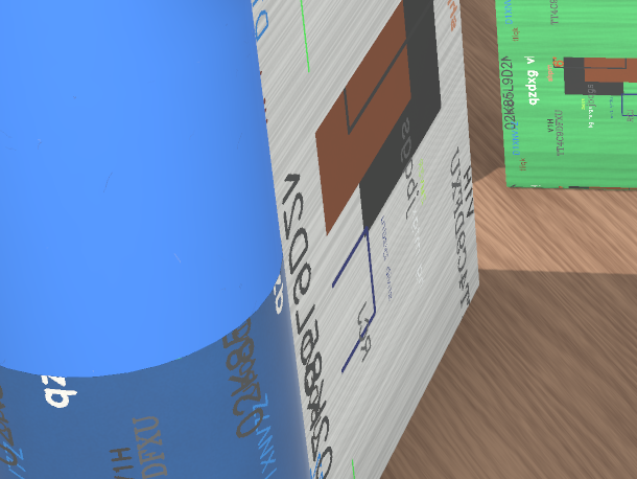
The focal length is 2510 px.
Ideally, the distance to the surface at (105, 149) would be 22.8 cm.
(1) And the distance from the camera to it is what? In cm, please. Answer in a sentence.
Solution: The camera is separated from the surface at (105, 149) by 56.4 cm.
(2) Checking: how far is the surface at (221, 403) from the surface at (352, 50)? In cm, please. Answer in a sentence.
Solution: The direct distance between the surface at (221, 403) and the surface at (352, 50) works out to 14.3 cm.
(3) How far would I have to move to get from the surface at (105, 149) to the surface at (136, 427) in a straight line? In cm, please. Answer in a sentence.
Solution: The segment joining the surface at (105, 149) and the surface at (136, 427) has a length of 7.9 cm.
